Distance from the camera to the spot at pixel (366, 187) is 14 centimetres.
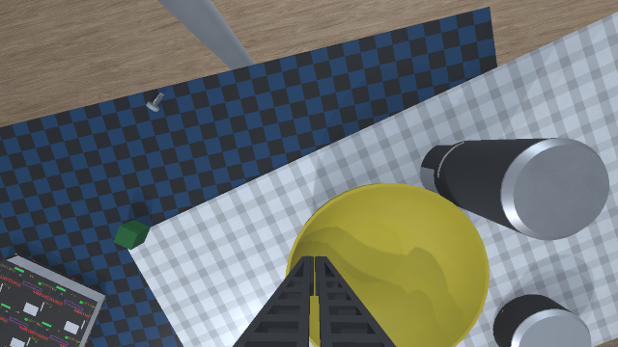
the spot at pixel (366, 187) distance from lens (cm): 14
